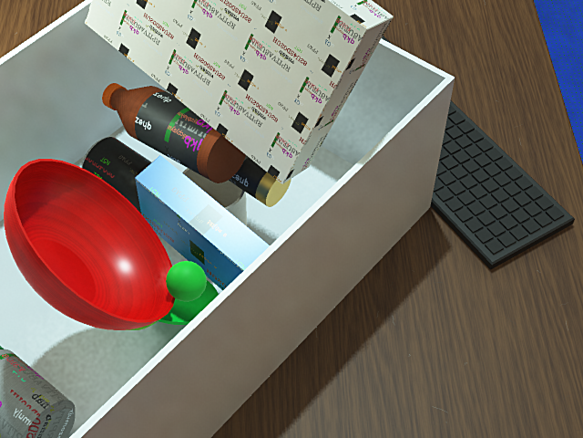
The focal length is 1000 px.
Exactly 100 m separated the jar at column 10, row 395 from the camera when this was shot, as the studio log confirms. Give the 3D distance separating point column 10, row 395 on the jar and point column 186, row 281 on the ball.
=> about 21.5 cm
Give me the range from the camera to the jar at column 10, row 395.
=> It looks closer to 99.5 cm, so I'd double-check that 100 m.
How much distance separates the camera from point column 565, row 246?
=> about 122.1 cm
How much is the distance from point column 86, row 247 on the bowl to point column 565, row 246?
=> about 57.5 cm
